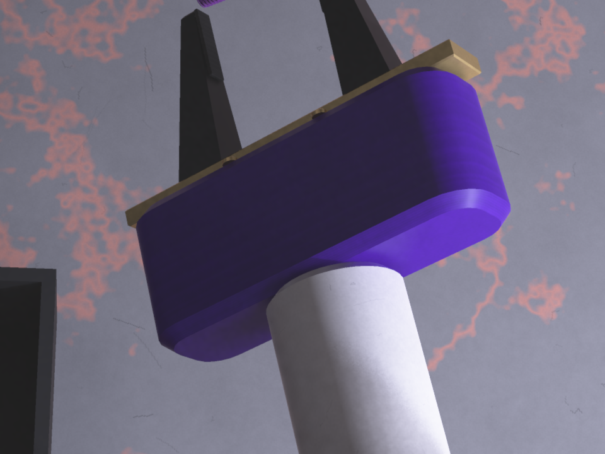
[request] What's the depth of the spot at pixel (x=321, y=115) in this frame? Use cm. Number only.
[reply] 54.2
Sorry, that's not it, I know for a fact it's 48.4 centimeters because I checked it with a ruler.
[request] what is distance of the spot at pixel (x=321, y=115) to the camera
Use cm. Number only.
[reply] 48.4
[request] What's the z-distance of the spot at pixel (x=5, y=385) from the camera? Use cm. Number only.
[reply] 67.7
